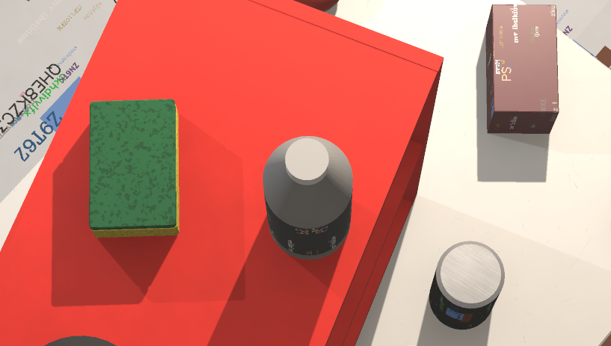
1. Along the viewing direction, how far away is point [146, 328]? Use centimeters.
about 130.7 cm
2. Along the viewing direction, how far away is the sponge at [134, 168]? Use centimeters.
about 130.8 cm
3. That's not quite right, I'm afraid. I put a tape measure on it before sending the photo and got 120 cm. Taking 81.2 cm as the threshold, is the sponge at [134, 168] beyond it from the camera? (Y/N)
Y
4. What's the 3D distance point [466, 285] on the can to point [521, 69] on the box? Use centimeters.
about 22.7 cm
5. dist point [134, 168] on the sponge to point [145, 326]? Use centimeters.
about 11.2 cm
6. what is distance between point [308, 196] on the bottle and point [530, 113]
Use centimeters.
about 53.8 cm
